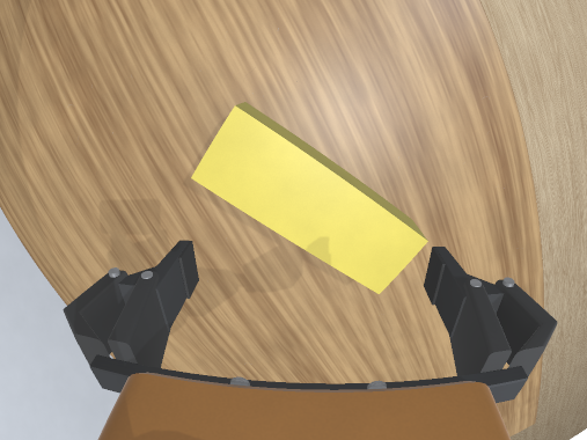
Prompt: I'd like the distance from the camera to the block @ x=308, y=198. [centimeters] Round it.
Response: about 22 cm

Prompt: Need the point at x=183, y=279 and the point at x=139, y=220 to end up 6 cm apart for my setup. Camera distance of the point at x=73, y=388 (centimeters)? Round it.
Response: about 43 cm

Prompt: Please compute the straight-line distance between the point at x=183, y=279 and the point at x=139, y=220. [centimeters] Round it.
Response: about 17 cm

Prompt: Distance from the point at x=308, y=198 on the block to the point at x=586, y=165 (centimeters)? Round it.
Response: about 161 cm

